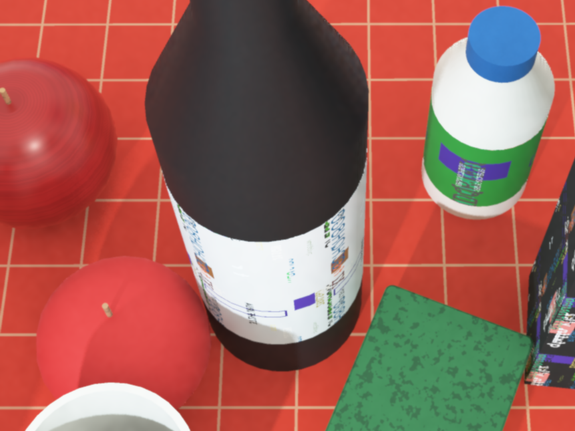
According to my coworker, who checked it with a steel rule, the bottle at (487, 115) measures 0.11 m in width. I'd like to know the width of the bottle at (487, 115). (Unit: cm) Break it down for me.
Real size ≈ 11.0 cm (your figure)
There's nothing to calculate: the width is 11.0 cm.
